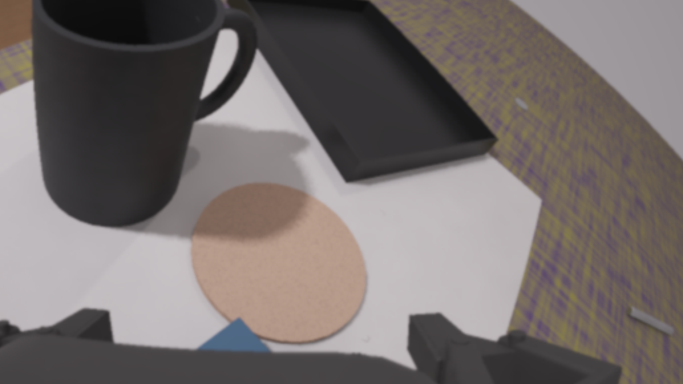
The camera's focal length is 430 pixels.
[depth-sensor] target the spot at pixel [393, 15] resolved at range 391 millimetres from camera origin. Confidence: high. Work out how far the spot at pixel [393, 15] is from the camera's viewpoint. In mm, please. 391 millimetres.
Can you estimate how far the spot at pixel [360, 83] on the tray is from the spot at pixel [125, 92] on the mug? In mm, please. 191 millimetres.
